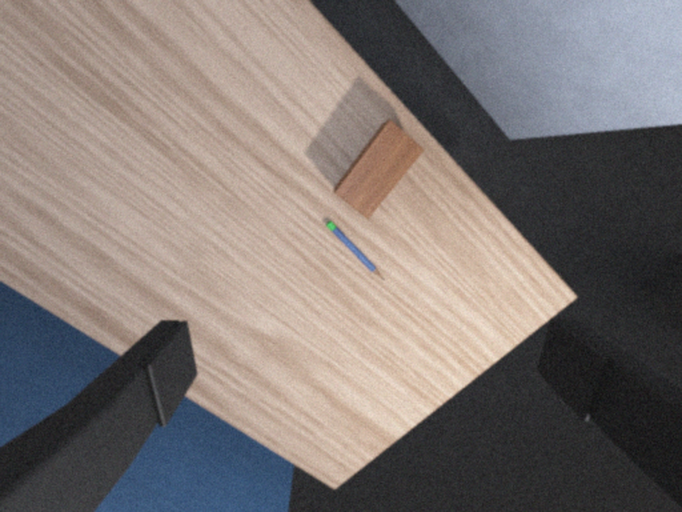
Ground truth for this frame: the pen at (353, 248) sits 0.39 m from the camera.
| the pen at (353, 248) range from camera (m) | 0.39 |
